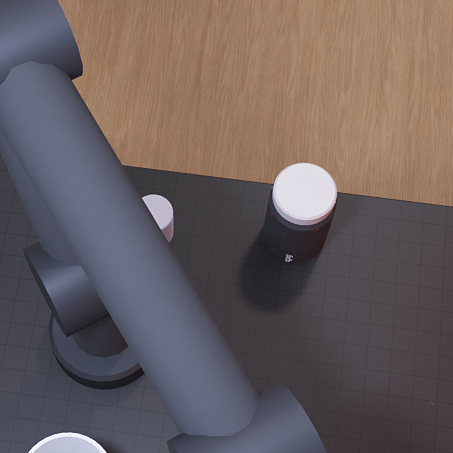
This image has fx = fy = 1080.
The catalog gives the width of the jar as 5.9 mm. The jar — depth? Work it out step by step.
5.9 mm can't be right, so I'll go by the picture.
Actual size ≈ 5.9 cm
Endpoints: (267, 206), (332, 219)
Apparent size = √((332 - 267)² + (219 - 206)²) = 66 px
Depth = focal length × actual size / apparent size = 1080 × 5.9 / 66 = 96.5 cm
